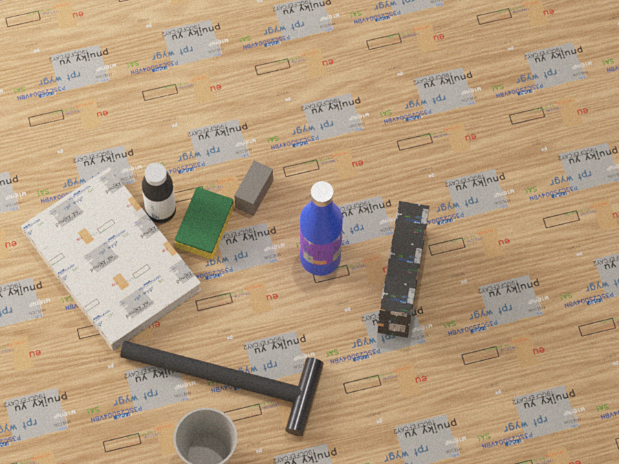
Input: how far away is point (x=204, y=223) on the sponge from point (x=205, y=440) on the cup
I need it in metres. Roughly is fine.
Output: 0.3 m.
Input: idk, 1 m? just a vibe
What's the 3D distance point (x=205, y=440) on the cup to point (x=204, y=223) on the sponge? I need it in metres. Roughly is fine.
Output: 0.3 m.
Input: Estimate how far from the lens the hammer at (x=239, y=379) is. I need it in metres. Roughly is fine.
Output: 3 m.
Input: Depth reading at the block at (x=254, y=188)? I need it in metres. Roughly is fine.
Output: 3.1 m.
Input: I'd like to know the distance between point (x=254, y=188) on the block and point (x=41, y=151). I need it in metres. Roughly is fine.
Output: 0.3 m.
